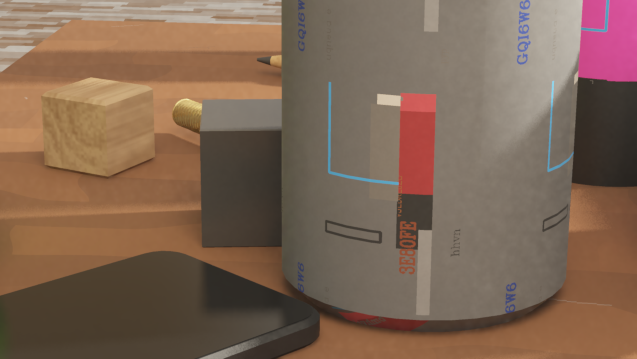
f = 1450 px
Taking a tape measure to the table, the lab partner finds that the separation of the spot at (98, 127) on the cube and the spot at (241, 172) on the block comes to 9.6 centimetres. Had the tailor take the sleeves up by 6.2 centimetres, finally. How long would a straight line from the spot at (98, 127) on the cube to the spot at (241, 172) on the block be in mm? The segment joining the spot at (98, 127) on the cube and the spot at (241, 172) on the block has a length of 96 mm.
